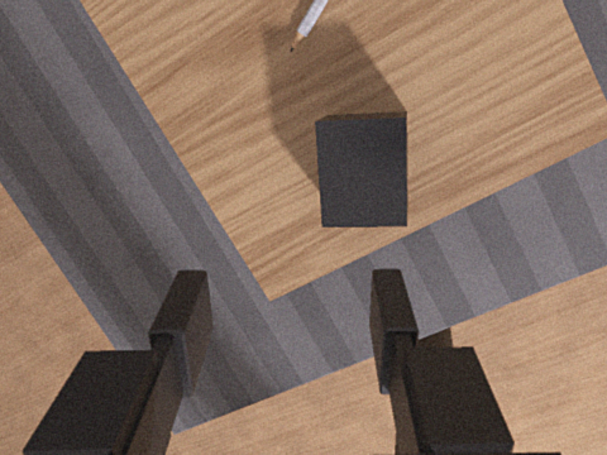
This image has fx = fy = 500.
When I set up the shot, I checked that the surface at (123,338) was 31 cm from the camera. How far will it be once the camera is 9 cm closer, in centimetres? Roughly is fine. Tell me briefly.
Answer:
That comes to 22 cm.
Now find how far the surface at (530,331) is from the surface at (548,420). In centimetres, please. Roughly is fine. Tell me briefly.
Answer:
It comes to 16 cm.
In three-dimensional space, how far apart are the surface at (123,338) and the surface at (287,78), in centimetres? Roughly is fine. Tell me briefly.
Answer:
It comes to 19 cm.
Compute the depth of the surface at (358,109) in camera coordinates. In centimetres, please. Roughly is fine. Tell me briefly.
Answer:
It's 24 cm away.
